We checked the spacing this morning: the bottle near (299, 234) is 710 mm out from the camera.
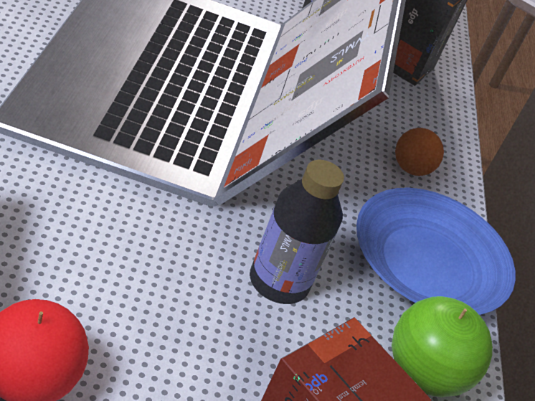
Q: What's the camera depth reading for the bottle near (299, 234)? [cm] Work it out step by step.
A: Depth = 71.0 cm, as given
There's nothing to calculate: the depth is 71.0 cm.
